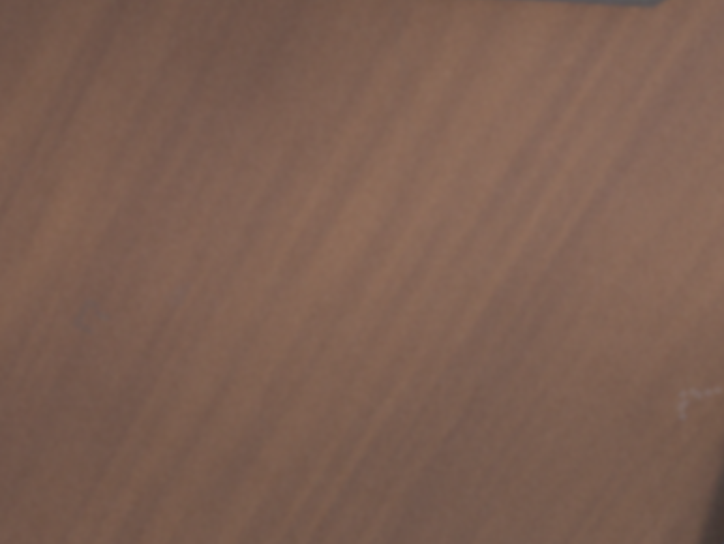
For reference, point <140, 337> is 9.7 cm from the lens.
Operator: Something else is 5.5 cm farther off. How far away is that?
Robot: 15.2 cm
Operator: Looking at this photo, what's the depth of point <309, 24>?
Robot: 8.6 cm
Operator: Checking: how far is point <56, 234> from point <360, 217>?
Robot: 2.5 cm
